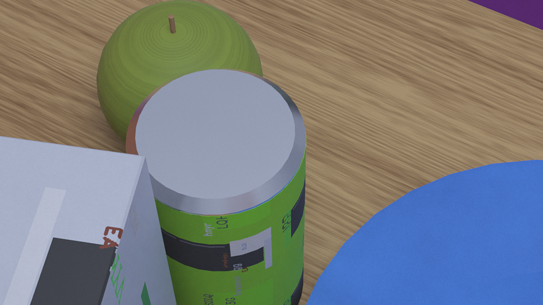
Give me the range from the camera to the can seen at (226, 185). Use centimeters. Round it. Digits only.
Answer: 35
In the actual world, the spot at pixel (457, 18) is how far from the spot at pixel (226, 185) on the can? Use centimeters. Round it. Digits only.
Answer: 25
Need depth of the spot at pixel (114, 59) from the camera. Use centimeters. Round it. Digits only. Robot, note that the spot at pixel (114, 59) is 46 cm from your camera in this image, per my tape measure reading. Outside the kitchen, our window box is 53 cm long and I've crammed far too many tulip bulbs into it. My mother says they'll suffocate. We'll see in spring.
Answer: 46
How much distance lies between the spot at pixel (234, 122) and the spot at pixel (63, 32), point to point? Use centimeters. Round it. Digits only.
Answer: 22
